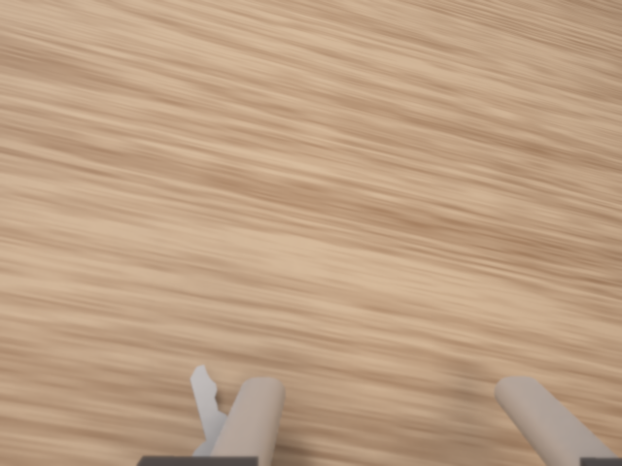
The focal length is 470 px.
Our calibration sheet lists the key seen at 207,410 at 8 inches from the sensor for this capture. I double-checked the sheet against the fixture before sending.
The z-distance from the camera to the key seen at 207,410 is 8 inches.
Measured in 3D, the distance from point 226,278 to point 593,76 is 15 inches.
